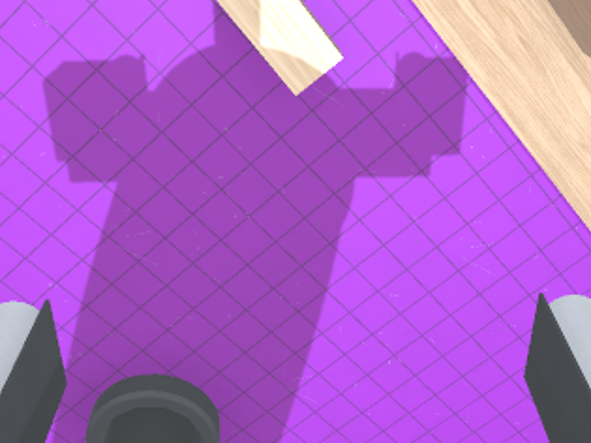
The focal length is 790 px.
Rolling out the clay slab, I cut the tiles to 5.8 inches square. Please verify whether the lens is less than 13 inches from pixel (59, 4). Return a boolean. false
